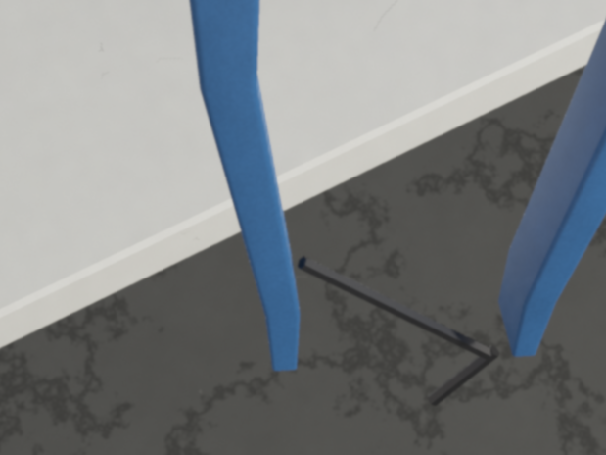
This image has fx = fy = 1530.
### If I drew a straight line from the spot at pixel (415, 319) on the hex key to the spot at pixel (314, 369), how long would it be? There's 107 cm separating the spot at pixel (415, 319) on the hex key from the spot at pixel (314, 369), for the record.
107 cm

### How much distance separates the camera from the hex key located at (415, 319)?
roughly 33.5 cm

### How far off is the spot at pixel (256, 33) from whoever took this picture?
roughly 26.3 cm

